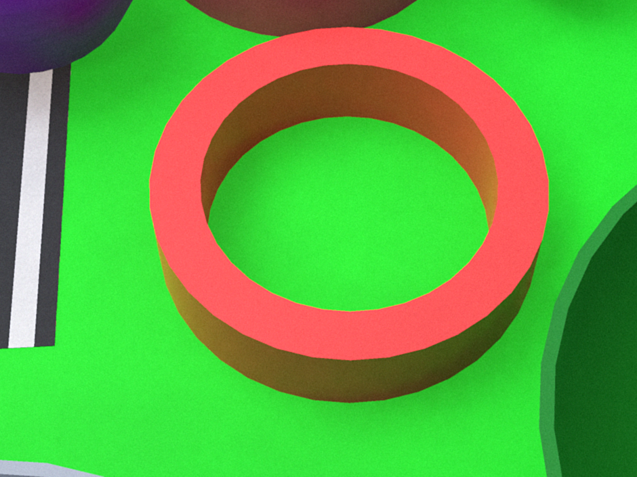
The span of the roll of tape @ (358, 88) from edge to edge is 3.9 inches.
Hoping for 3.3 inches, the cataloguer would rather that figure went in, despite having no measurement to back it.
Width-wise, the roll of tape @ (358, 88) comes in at 3.9 inches.
